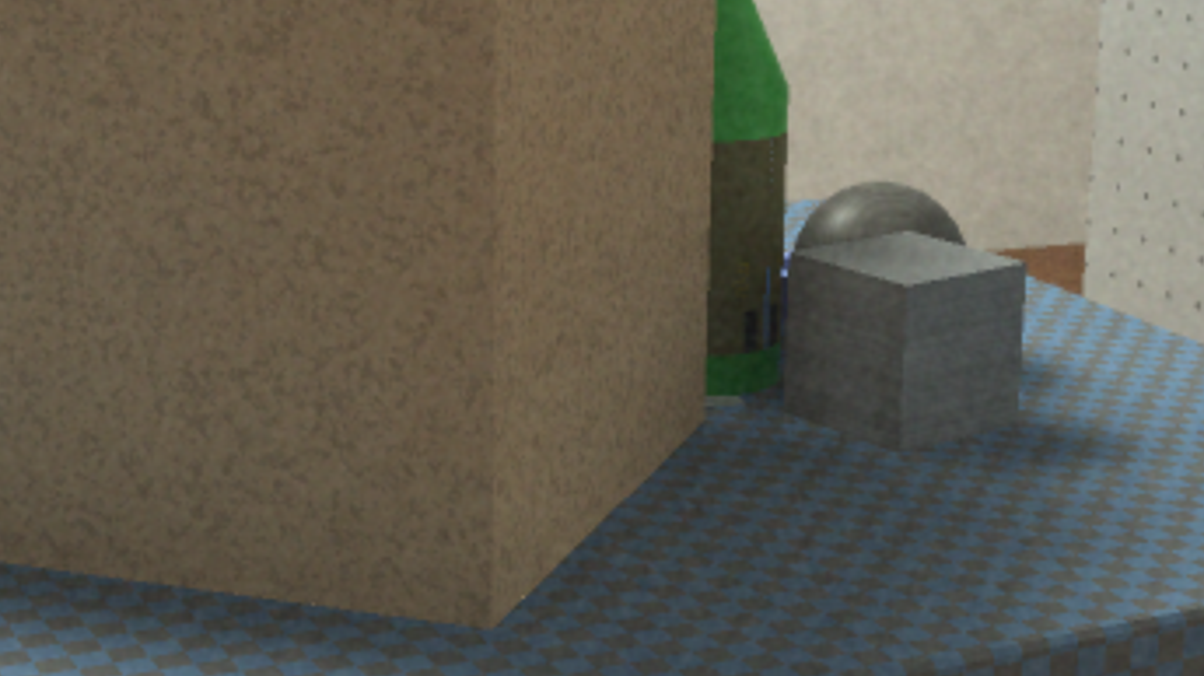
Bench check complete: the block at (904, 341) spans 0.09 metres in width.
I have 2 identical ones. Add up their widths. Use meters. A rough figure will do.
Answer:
0.18 metres
